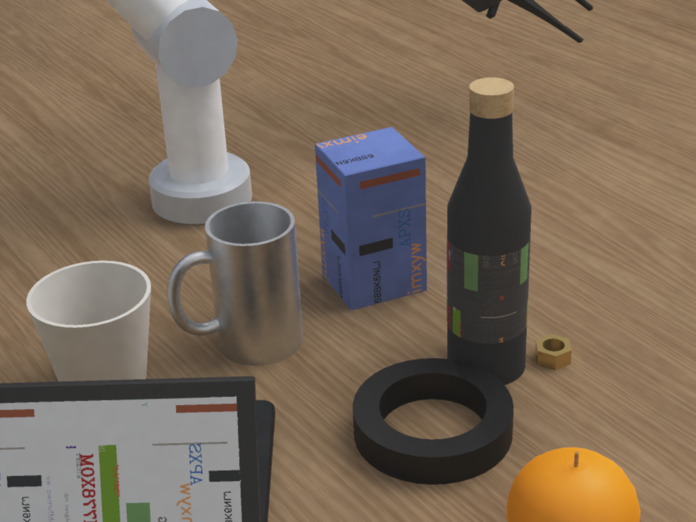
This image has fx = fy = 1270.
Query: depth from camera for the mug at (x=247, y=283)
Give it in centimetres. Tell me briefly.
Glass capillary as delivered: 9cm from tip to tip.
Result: 95.2 cm.
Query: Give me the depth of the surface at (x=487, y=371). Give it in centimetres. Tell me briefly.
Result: Somewhere near 94.7 cm.
